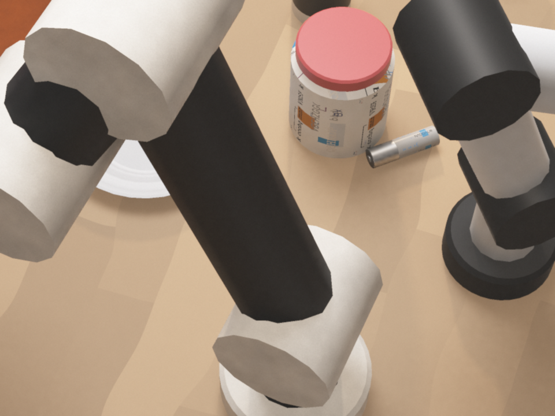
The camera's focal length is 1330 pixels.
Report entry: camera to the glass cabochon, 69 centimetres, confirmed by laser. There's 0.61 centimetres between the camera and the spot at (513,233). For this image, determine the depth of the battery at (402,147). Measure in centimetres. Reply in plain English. It's 118 centimetres away.
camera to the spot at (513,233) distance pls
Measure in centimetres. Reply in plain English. It looks closer to 103 centimetres, so I'd double-check that 0.61 centimetres.
